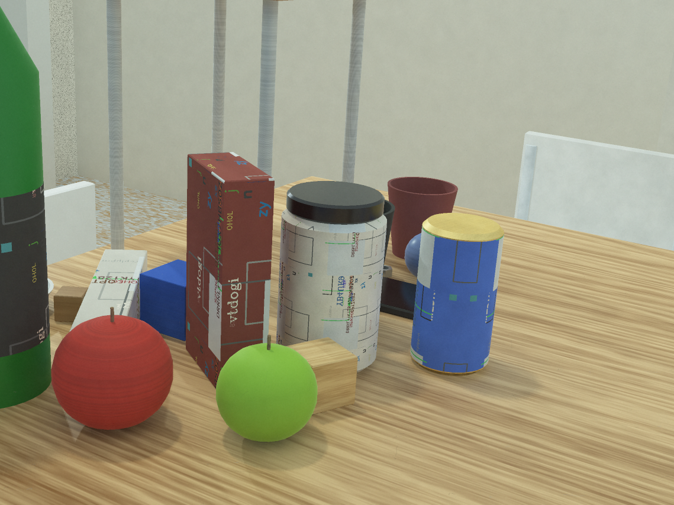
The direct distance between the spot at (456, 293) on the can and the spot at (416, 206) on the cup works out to 27.8 cm.
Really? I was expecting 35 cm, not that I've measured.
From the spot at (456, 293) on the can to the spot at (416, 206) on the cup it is 27.8 cm.
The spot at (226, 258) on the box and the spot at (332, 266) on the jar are 8.4 cm apart.
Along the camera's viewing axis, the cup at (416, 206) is 99.7 cm out.
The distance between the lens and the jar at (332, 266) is 70.7 cm.
